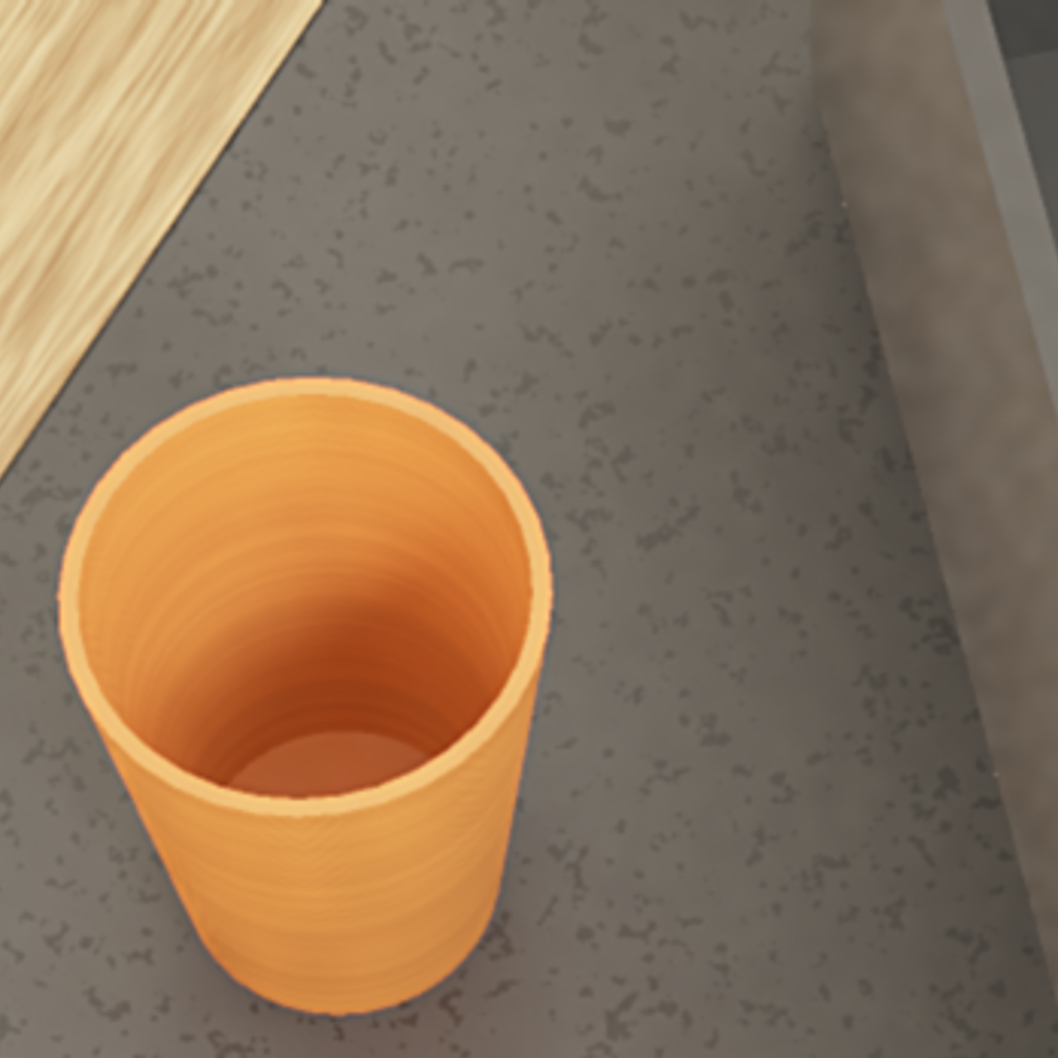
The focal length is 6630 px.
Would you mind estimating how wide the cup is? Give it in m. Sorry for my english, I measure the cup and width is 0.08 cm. That 0.08 cm doesn't fit this picture. I'd estimate 0.08 m.
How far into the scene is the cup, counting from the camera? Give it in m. 1.21 m.
